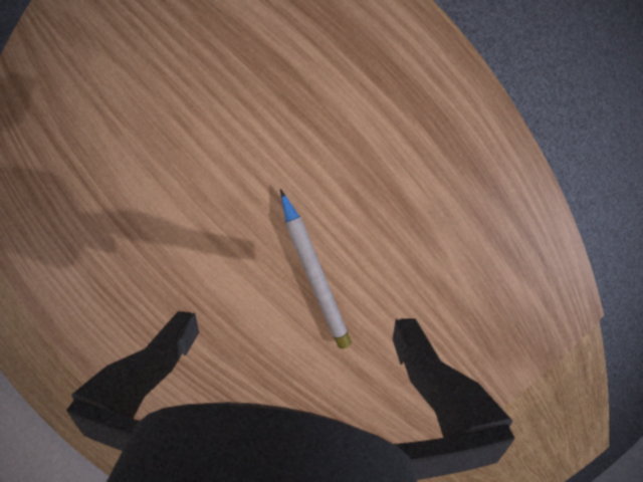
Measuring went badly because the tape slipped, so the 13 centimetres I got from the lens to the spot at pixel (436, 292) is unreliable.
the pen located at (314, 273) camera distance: 15.9 centimetres.
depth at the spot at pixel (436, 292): 17.1 centimetres.
